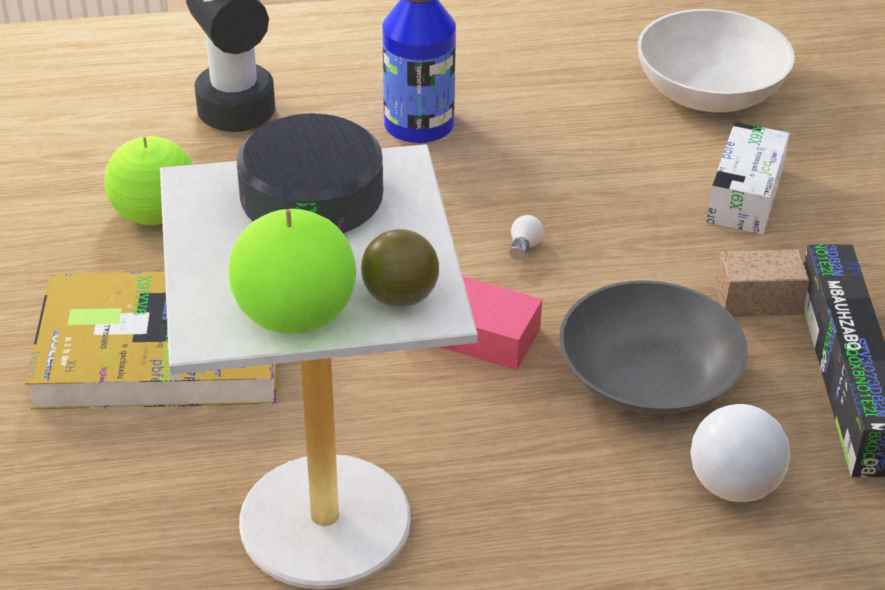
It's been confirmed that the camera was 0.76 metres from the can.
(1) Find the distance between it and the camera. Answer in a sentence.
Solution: The camera is separated from the can by 0.76 metres.
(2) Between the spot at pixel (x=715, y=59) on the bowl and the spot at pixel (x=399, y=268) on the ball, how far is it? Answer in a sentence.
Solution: The vector from the spot at pixel (x=399, y=268) on the ball to the spot at pixel (x=715, y=59) on the bowl has a length of 0.629 metres.
